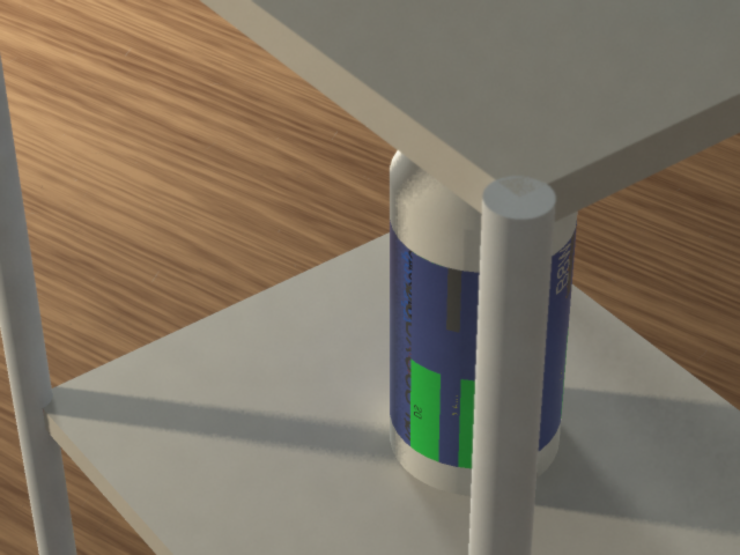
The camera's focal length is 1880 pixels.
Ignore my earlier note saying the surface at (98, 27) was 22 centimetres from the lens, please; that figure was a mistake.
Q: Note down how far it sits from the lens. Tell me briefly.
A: Looks like 158.2 centimetres.
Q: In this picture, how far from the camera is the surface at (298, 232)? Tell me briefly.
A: Estimated at 136 centimetres.
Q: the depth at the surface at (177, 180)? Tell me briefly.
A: Maybe 141.1 centimetres.
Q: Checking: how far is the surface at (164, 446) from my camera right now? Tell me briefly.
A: The camera is 76.9 centimetres from the surface at (164, 446).
